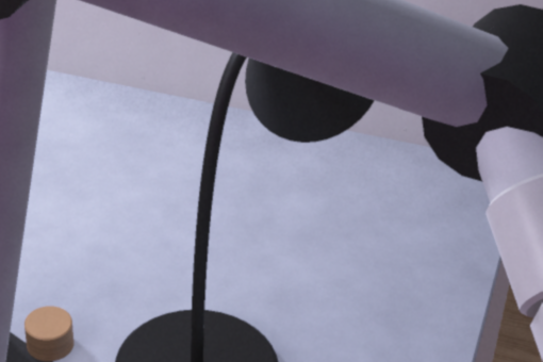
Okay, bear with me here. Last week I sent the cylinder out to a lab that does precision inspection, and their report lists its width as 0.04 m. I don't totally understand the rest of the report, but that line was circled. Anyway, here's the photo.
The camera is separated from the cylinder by 1.14 m.
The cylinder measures 0.04 m across.
